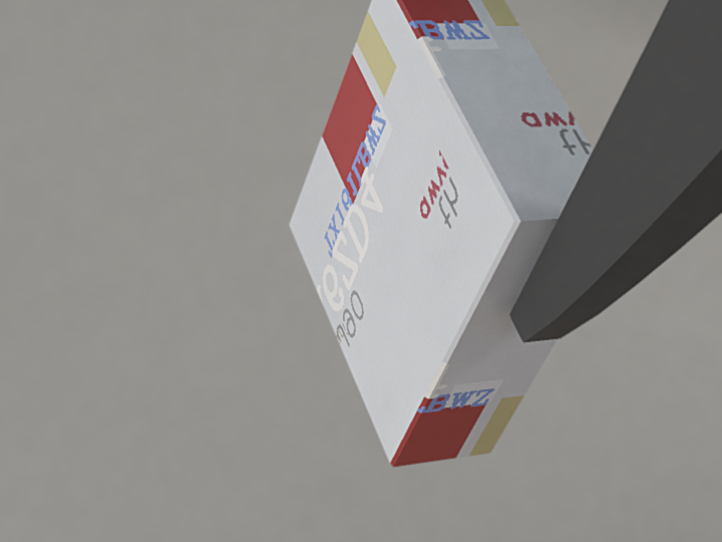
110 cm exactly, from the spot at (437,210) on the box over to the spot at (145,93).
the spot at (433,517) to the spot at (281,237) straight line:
28.3 cm
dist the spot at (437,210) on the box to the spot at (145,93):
110 cm
